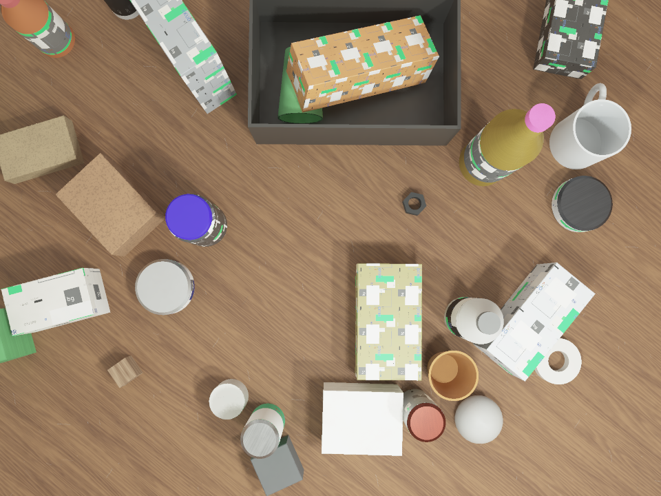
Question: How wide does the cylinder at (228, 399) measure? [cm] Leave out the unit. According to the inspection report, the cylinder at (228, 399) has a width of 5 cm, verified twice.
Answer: 5

